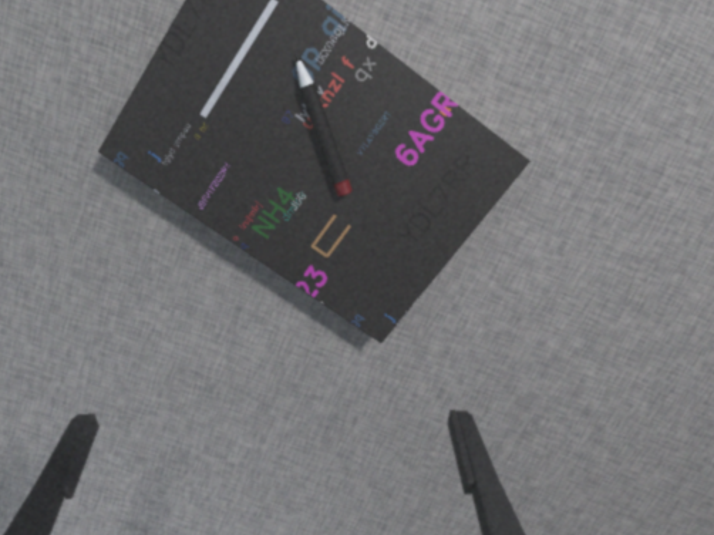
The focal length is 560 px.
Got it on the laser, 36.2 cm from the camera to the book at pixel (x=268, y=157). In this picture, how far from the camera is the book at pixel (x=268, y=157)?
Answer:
36.2 cm.
